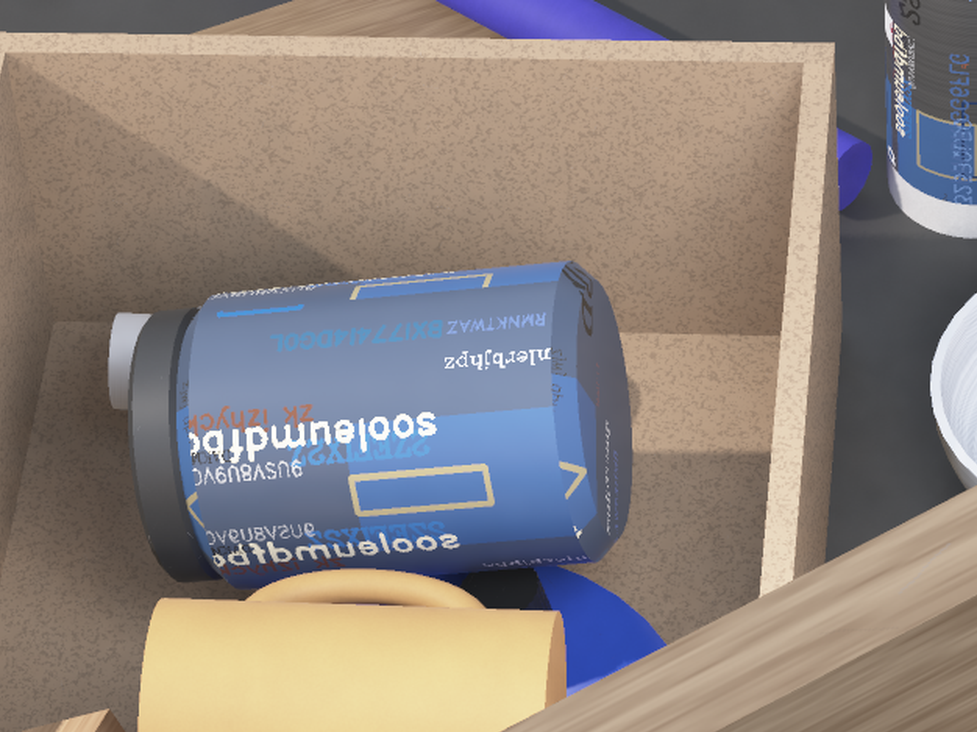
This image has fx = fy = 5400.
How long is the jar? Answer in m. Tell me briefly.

The true length of the jar, not its pixel size, is 0.15 m.

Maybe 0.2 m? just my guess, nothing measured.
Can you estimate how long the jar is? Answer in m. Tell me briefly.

The true length of the jar, not its pixel size, is 0.15 m.

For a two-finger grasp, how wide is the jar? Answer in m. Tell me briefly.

Width-wise, the jar comes in at 0.08 m.

